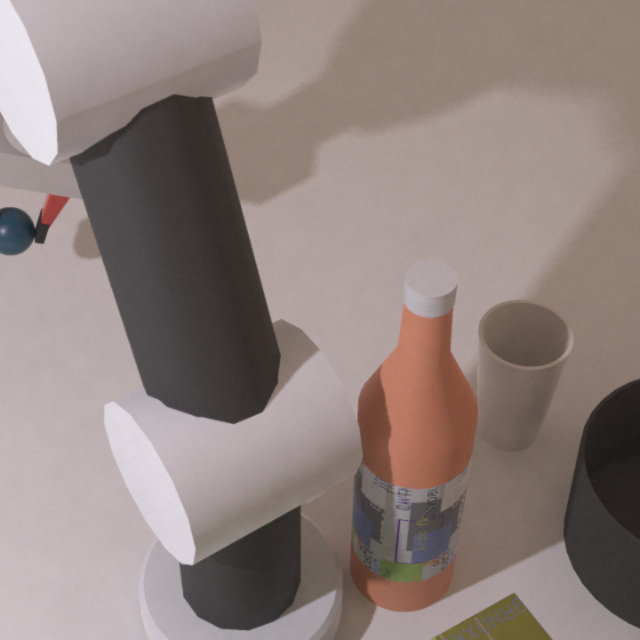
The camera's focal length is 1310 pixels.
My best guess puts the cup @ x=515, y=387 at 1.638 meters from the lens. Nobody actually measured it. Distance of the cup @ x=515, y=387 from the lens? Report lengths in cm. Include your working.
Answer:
Actual span ≈ 12.0 cm
Endpoints: (525, 448), (526, 300)
Span in the image = √((526 - 525)² + (448 - 300)²) = 148 px
Distance = focal length × actual span / span in the image = 1310 × 12.0 / 148 = 106.2 cm
